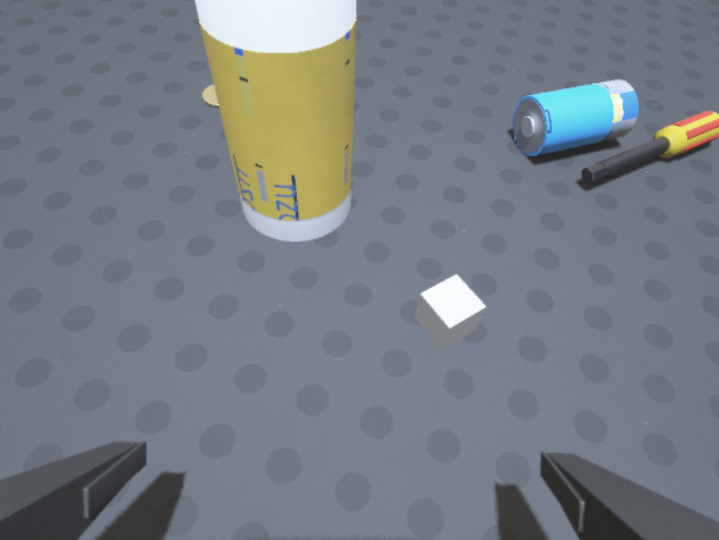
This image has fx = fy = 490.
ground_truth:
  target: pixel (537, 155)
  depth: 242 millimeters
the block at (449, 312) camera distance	171 millimeters.
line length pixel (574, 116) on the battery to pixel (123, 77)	240 millimeters.
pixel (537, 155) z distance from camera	242 millimeters.
